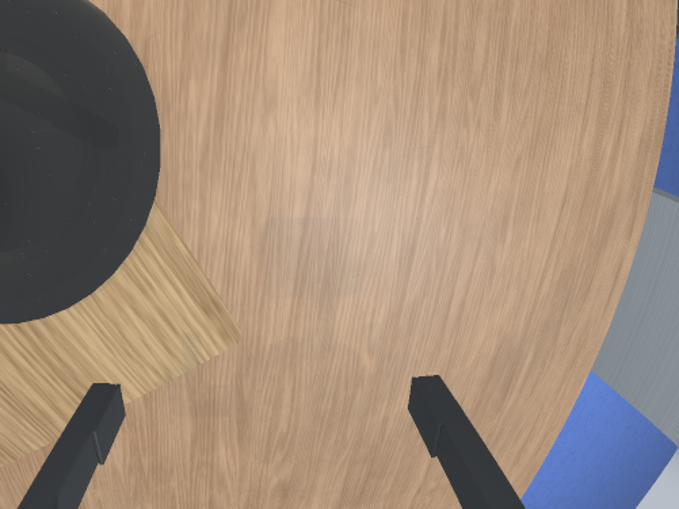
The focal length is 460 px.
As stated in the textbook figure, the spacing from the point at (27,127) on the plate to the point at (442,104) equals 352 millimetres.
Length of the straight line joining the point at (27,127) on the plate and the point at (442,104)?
352 millimetres
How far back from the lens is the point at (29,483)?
391 millimetres
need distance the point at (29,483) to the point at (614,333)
2021 millimetres
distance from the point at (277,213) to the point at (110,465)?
330 millimetres
